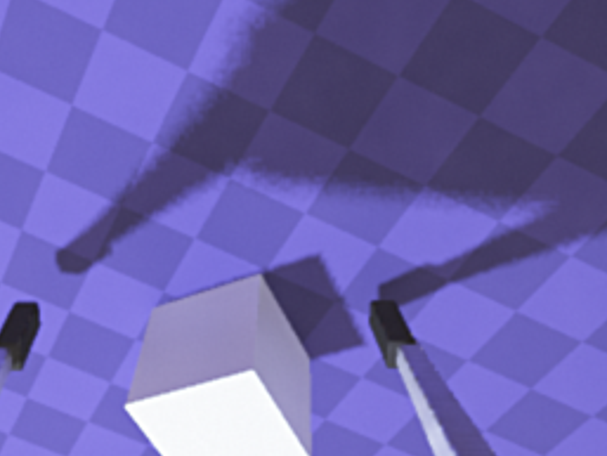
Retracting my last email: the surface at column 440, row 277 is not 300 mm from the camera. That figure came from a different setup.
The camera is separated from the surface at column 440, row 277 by 182 mm.
